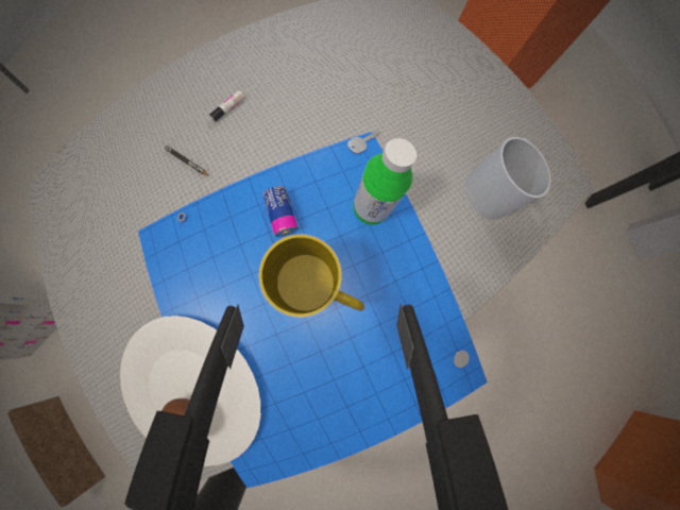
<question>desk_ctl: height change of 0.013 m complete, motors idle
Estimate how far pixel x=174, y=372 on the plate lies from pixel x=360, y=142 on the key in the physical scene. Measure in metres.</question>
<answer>0.439</answer>
